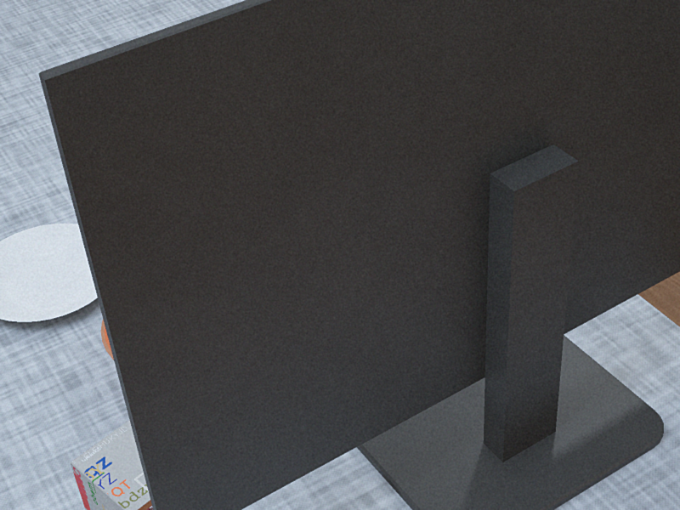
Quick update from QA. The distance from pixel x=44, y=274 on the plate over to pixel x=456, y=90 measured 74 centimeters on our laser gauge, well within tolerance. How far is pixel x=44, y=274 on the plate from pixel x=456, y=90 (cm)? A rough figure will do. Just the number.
74
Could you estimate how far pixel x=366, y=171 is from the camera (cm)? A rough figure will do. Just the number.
90
